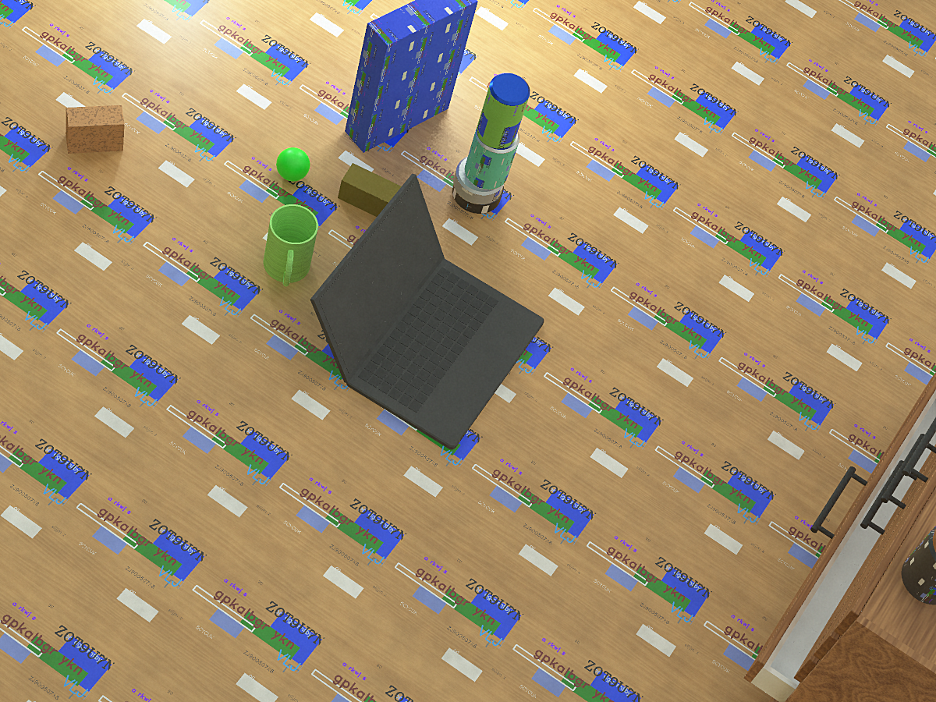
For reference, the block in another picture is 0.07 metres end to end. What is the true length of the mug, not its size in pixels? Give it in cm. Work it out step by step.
Distance ≈ 315.9 cm
Edge pixels: (282, 281), (297, 205)
Apparent size = sqrt((297 - 282)^2 + (281 - 205)^2) = 77 px
Focal length ≈ 1950 px
True size = distance * apparent size / focal length = 315.9 * 77 / 1950 = 12.5 cm
